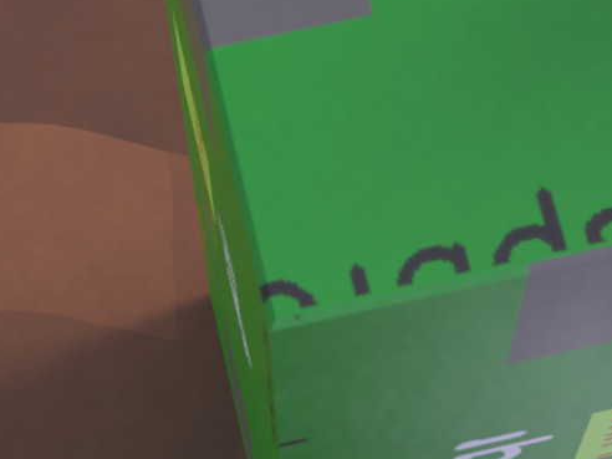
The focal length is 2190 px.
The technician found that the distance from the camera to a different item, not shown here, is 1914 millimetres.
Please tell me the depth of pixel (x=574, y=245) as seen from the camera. 208 millimetres.
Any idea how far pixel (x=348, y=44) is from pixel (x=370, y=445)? 56 millimetres.
